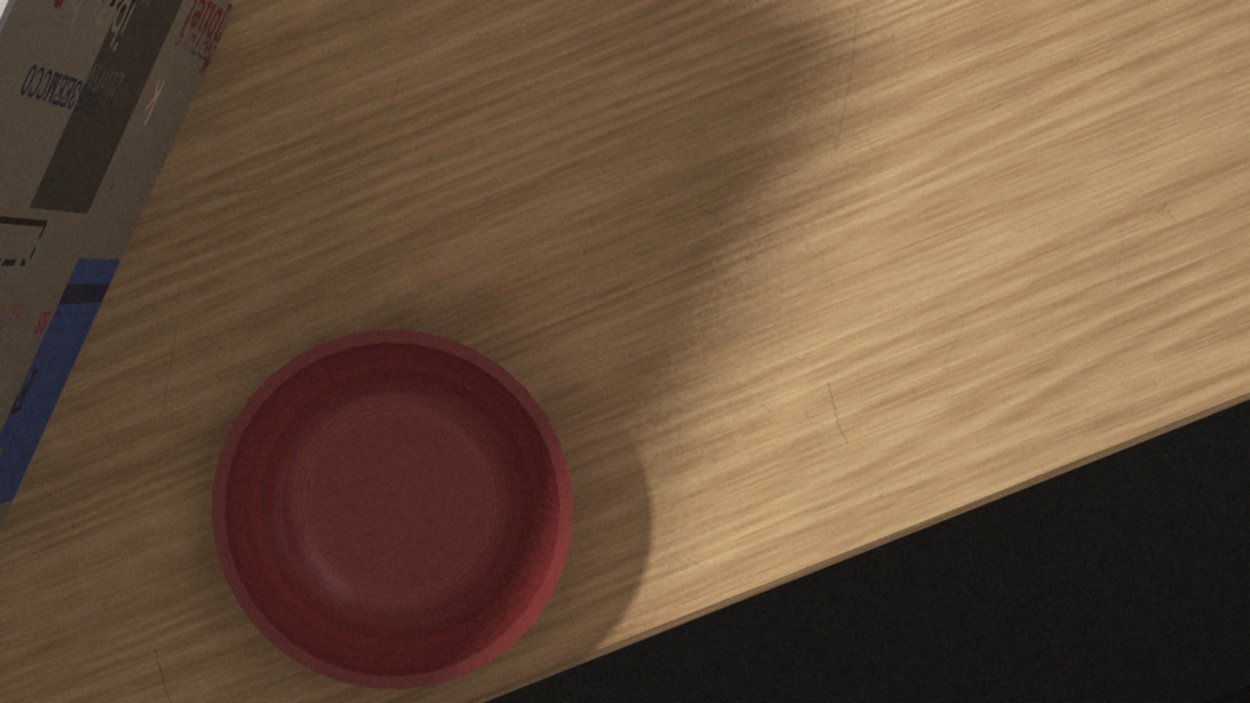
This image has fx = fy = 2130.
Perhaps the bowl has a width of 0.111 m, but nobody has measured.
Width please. About 0.083 m.
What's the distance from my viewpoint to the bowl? Roughly 0.505 m.
